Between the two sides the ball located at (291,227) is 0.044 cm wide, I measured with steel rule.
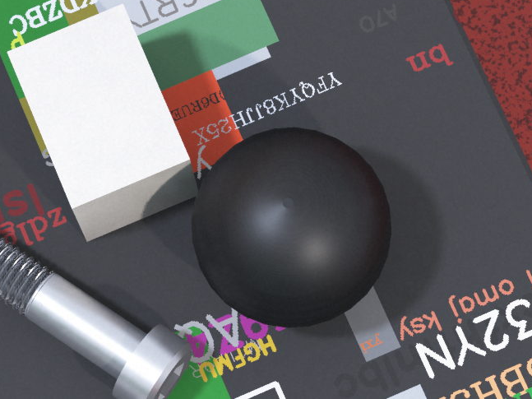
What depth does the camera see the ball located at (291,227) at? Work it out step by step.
0.044 cm can't be right, so I'll go by the picture.
True size ≈ 5.6 cm
Edges: (191, 227), (390, 227)
Size in pixels = 390 - 191 = 199 px
Focal length ≈ 2720 px
Depth = focal length · true size / size in pixels = 2720 · 5.6 / 199 = 76.5 cm
